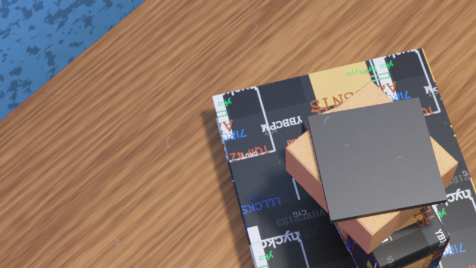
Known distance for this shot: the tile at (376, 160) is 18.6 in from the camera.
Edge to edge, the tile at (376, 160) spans 2.4 in.
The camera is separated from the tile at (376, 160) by 18.6 in.
